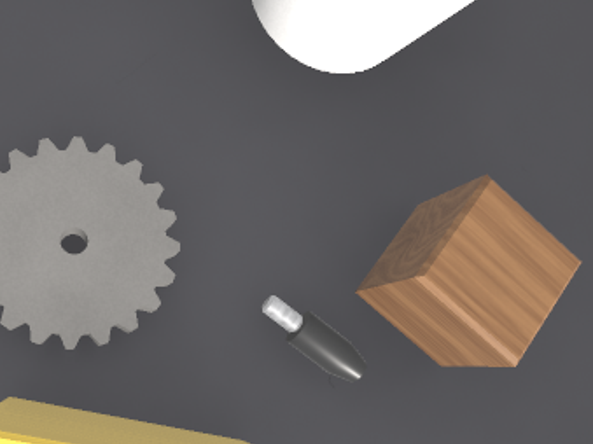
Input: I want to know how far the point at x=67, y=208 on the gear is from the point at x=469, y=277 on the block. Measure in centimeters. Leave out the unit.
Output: 9.9
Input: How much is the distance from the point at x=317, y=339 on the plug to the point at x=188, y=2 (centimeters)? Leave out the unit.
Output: 10.1
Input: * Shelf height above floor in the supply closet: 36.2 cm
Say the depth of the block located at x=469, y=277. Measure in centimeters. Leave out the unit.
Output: 15.9
